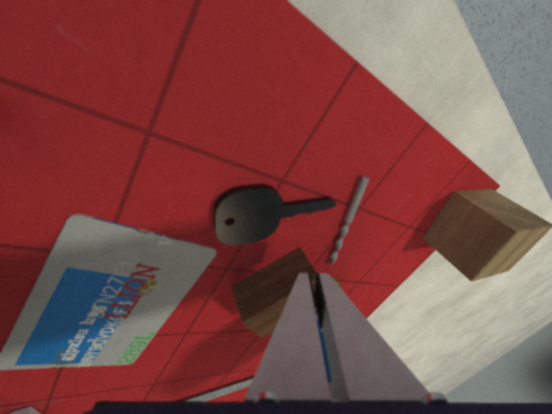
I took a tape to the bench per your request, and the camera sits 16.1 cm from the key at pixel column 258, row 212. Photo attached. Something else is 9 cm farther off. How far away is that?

25.1 cm

